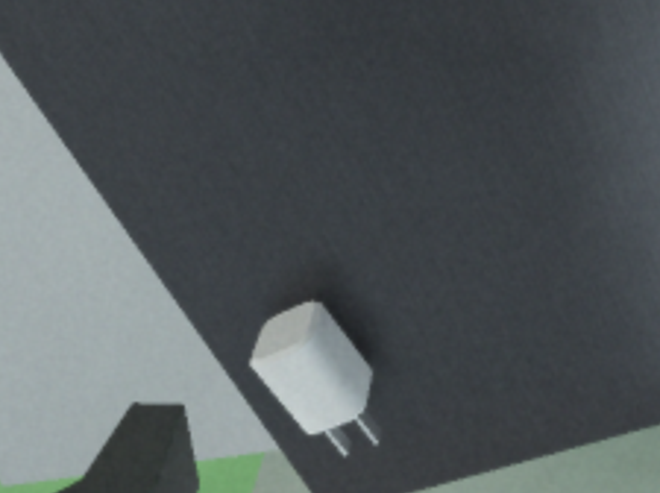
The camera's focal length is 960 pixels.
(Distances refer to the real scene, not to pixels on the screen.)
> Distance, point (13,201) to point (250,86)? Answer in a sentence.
The direct distance between point (13,201) and point (250,86) works out to 3.8 inches.
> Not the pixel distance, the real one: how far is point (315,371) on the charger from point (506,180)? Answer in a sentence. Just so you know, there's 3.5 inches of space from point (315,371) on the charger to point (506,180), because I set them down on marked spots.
Between point (315,371) on the charger and point (506,180), the distance is 3.5 inches.
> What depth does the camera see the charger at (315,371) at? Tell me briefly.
The charger at (315,371) sits 12.8 inches from the camera.
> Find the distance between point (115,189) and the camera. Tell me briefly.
The depth of point (115,189) is 13 inches.
